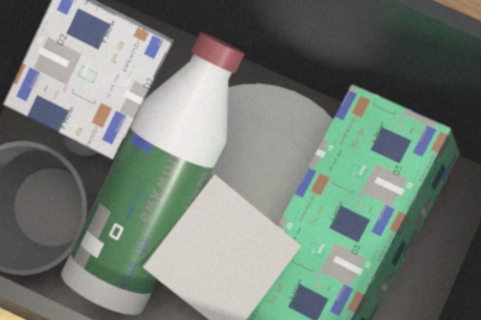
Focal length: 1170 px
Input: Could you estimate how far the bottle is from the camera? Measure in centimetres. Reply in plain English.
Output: Roughly 70.9 centimetres.
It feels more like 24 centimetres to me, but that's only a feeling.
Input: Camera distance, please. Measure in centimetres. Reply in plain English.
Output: Its depth is about 70.9 centimetres.
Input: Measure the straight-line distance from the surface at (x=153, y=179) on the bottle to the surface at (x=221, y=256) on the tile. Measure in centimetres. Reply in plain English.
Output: Approximately 6.7 centimetres.
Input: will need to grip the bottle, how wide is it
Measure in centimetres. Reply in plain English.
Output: Just about 5.5 centimetres.
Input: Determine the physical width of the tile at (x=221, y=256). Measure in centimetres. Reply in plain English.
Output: About 7.3 centimetres.
